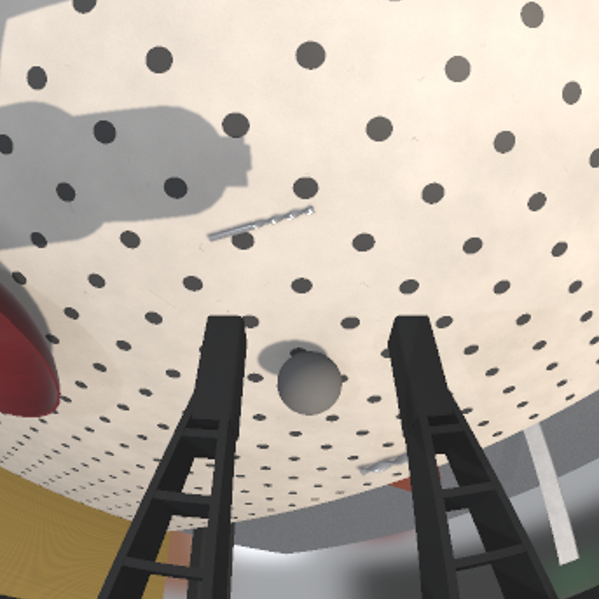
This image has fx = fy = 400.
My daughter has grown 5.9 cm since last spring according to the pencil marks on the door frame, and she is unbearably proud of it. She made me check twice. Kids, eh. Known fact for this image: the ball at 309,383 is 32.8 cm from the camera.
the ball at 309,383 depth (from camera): 32.8 cm
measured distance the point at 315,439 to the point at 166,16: 48.3 cm
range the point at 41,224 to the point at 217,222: 14.6 cm
